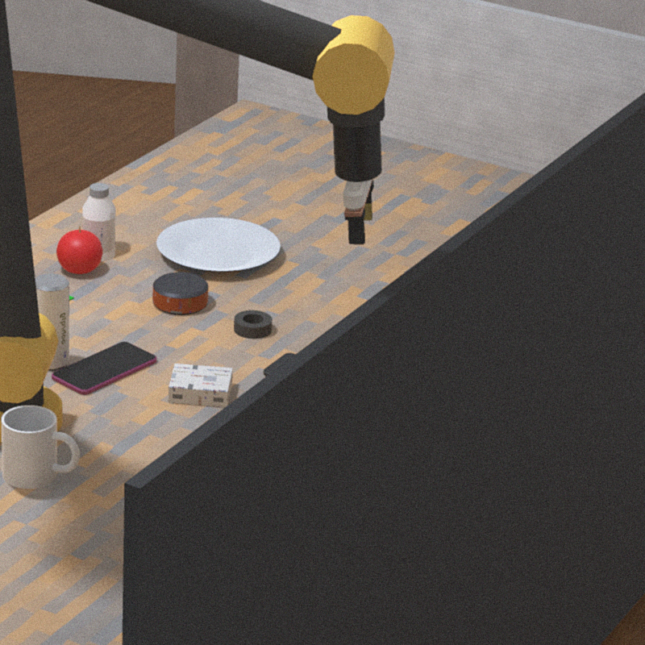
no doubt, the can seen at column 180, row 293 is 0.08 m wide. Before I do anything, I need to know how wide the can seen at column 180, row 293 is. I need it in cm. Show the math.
Actual size = 8.0 cm (as stated)
So the width is 8.0 cm.
